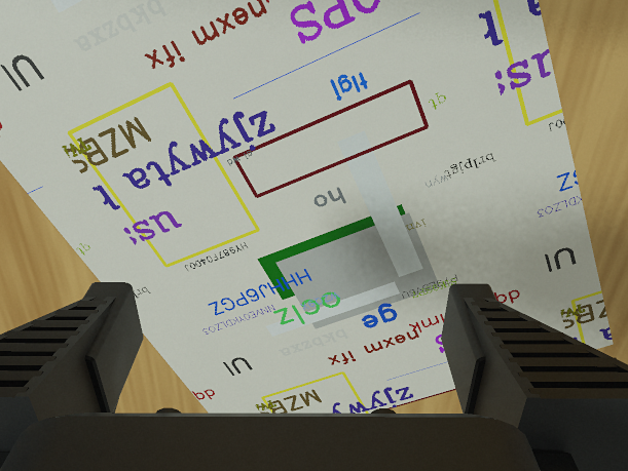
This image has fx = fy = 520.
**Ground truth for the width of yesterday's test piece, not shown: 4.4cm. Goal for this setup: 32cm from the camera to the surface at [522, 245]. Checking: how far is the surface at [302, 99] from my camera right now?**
~19.7cm.

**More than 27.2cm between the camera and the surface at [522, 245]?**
No.

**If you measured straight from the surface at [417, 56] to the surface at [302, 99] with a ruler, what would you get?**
~4.5cm.

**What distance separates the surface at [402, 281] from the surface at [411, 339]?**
~3.6cm.

